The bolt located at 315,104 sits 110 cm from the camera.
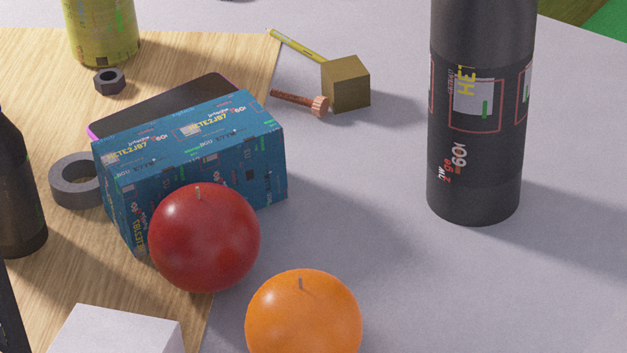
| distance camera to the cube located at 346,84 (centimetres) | 109.7 |
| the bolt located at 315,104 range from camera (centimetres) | 110 |
